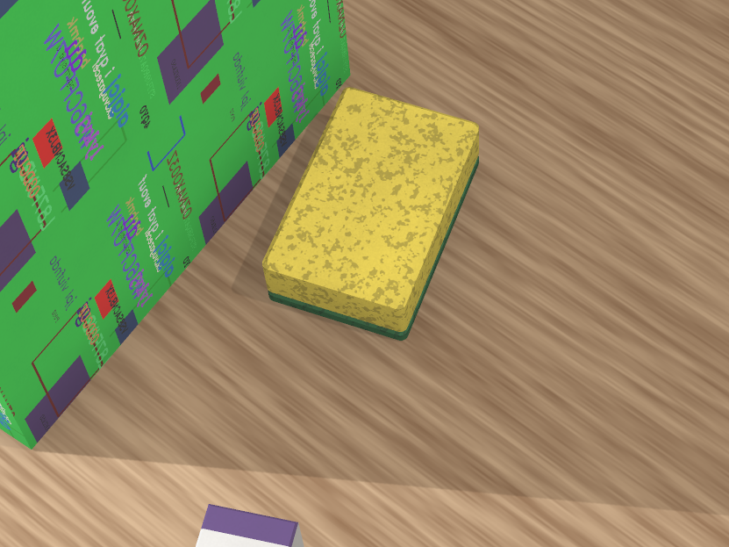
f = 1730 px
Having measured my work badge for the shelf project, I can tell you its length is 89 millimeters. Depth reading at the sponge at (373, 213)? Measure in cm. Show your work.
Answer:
Physical size ≈ 8.9 cm
Edge pixels: (327, 317), (414, 105)
Size in the image = sqrt((414 - 327)^2 + (317 - 105)^2) = 229 px
Depth = focal length * physical size / size in the image = 1730 * 8.9 / 229 = 67.2 cm
